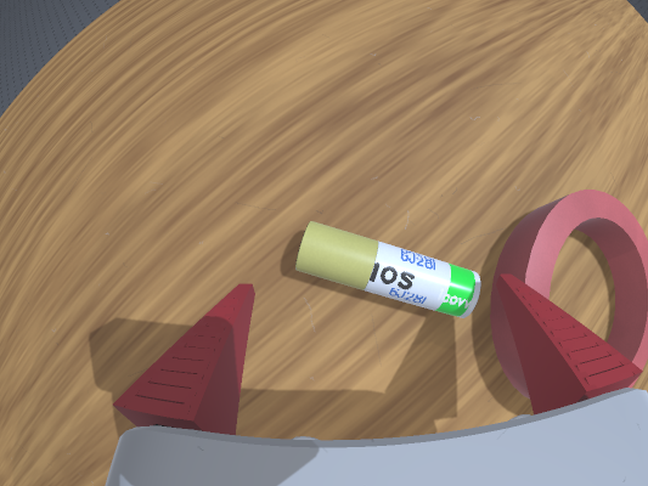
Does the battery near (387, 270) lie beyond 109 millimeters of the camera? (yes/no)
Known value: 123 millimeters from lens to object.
Yes
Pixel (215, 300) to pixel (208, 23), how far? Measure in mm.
180
